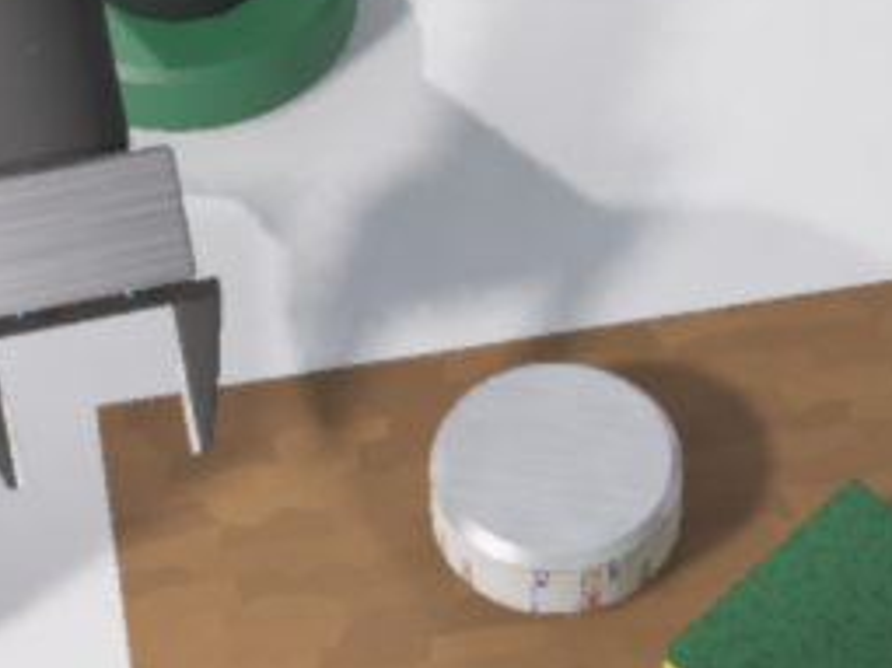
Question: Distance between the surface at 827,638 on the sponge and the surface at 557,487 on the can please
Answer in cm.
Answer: approx. 10.3 centimetres

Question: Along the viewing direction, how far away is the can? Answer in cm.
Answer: approx. 104 centimetres

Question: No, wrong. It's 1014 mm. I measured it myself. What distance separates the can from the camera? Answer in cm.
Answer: 101.4 centimetres

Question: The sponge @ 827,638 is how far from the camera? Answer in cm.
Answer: approx. 98.7 centimetres

